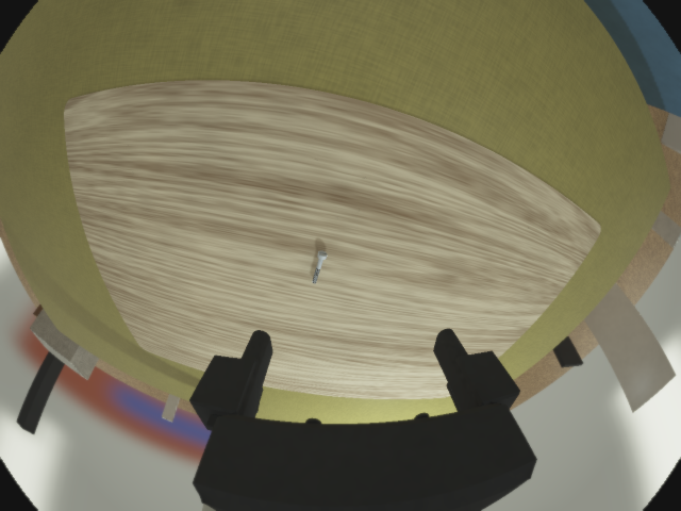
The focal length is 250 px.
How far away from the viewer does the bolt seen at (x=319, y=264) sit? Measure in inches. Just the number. 7.9
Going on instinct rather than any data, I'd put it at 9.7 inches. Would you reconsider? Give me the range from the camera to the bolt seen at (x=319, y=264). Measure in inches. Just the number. 7.9
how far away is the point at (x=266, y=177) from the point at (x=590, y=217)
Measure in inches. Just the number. 13.1
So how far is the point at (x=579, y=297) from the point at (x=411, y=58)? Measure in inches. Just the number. 16
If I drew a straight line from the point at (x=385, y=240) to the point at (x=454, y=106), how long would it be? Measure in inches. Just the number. 4.5
